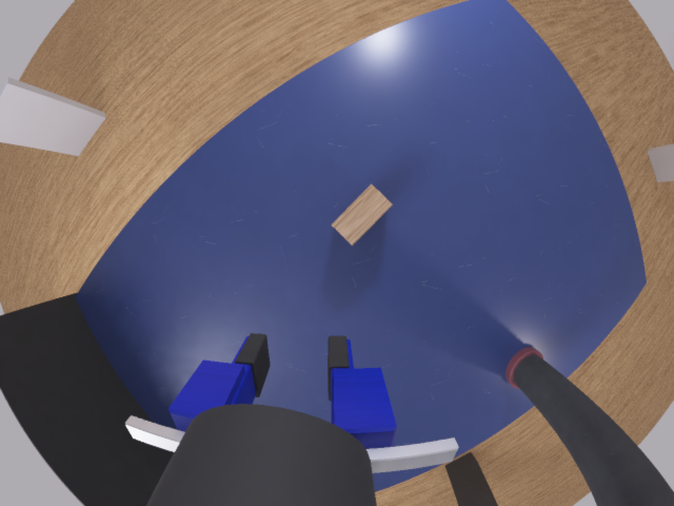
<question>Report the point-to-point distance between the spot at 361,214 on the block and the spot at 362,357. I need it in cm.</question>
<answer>Around 25.2 cm.</answer>
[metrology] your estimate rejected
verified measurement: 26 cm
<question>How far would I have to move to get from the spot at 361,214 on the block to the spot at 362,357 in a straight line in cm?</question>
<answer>You said it's 26 cm.</answer>
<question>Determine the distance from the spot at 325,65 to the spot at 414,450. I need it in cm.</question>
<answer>It comes to 53.7 cm.</answer>
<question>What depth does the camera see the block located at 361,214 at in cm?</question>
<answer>It's 38 cm away.</answer>
